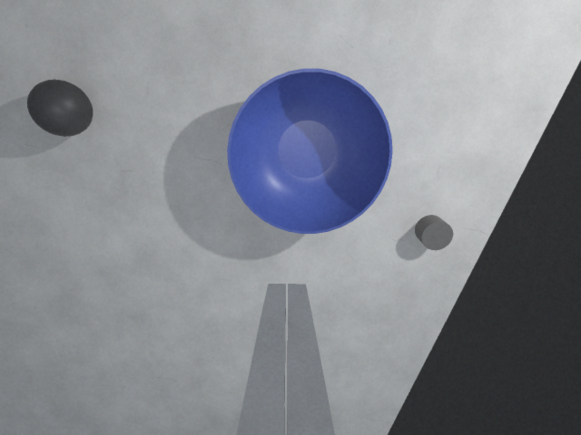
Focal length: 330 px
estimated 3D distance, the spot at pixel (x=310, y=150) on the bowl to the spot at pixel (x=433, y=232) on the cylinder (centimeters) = 18
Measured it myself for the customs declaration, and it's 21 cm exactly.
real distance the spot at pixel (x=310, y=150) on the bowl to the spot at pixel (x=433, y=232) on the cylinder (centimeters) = 21
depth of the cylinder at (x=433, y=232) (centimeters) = 47
